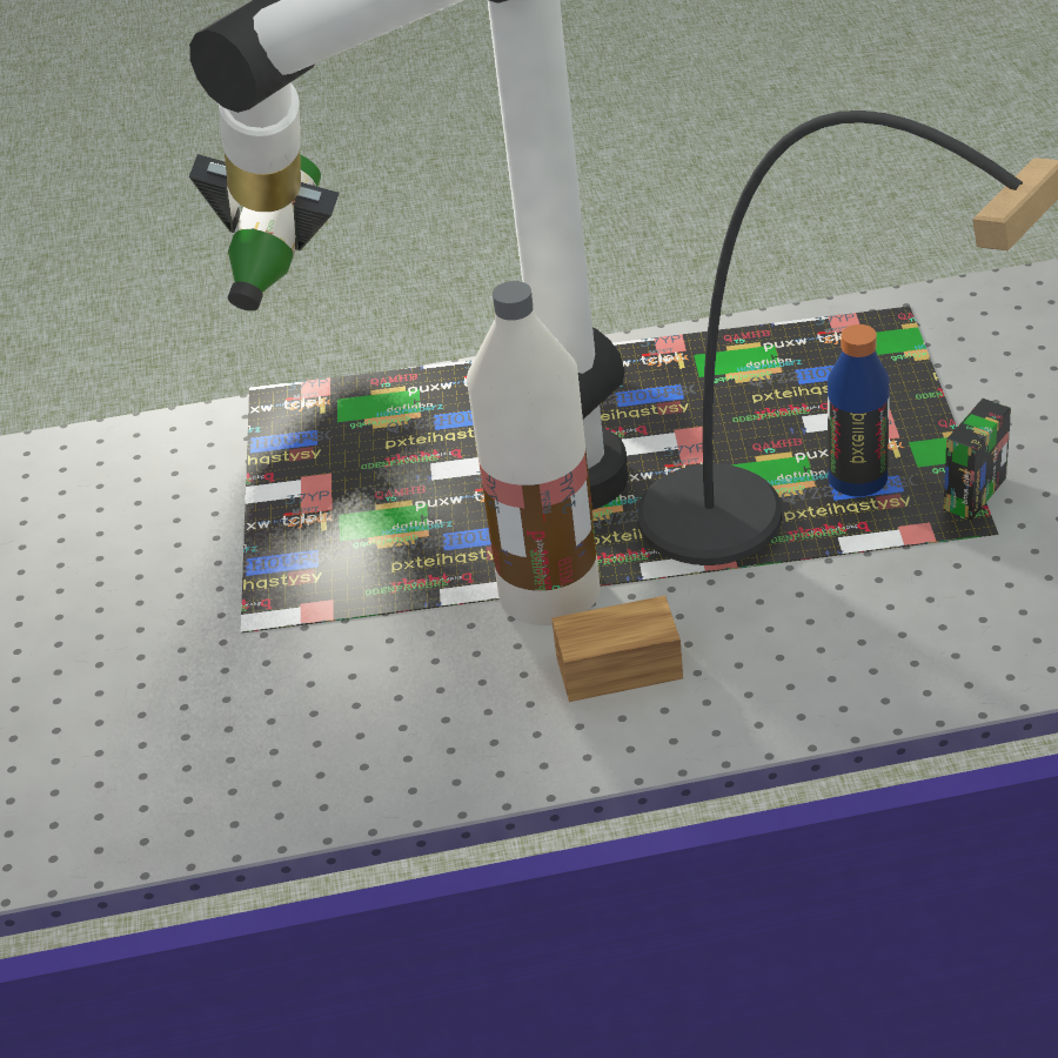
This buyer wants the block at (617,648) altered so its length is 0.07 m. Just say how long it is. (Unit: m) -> 0.1 m
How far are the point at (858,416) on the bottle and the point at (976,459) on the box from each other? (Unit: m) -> 0.11 m
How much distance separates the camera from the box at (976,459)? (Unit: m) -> 1.78 m
